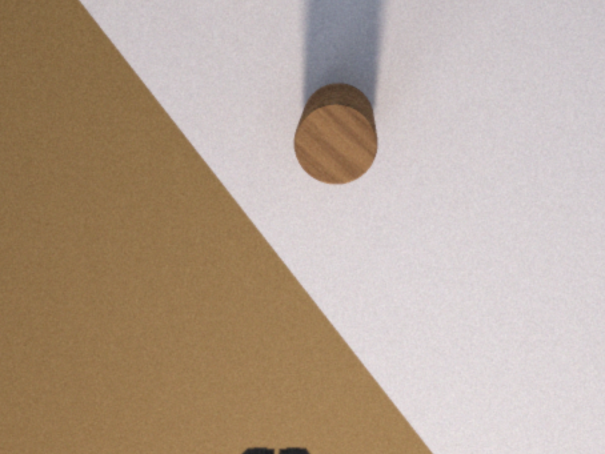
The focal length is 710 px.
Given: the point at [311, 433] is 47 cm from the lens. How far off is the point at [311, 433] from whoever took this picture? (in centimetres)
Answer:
47 cm
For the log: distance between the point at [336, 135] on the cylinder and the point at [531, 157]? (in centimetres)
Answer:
13.1 cm
